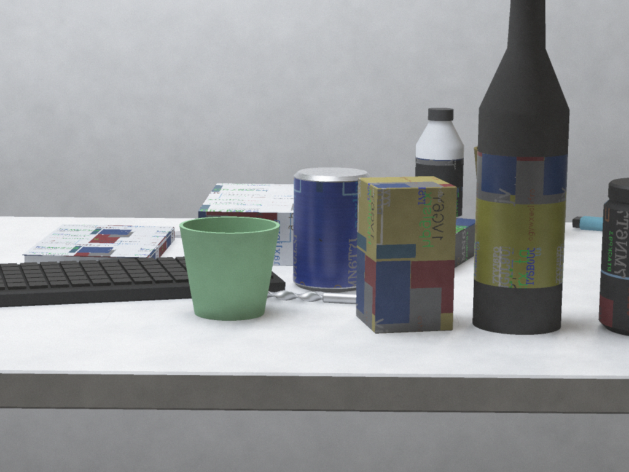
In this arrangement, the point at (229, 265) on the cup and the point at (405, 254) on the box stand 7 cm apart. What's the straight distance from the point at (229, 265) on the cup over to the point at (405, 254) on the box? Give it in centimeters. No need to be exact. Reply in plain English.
7 cm, going by the figure you gave.
